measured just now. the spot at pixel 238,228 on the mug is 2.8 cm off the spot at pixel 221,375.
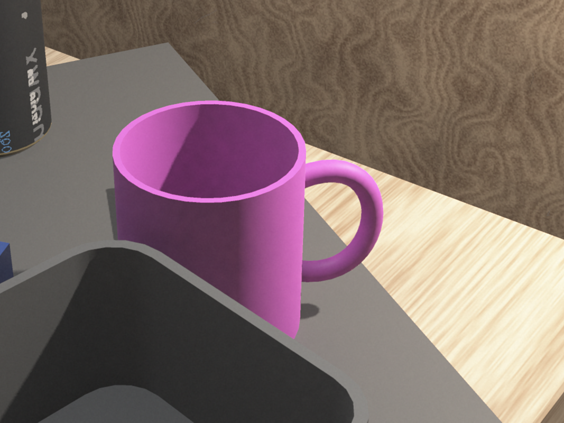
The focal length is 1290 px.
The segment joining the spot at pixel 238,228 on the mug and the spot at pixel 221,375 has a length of 2.8 cm.
